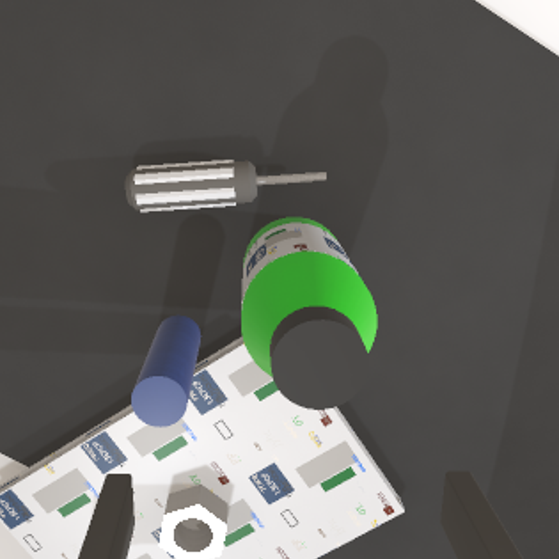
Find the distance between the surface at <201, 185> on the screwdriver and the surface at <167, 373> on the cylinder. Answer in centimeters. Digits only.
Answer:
8.4
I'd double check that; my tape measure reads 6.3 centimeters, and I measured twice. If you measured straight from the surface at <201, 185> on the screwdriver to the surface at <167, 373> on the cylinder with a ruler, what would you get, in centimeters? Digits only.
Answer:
6.3
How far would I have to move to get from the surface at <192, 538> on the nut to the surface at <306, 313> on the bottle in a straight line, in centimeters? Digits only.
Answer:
14
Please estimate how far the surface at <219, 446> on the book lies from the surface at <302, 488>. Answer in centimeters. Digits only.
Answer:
3.7
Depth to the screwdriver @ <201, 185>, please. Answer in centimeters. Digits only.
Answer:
19.9
